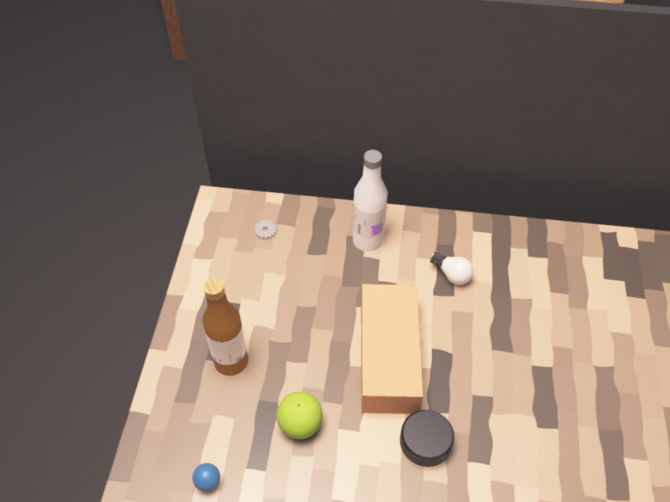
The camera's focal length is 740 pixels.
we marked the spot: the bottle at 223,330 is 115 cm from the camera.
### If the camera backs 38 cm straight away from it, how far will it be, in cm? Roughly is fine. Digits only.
153

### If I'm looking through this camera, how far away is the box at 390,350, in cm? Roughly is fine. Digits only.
122

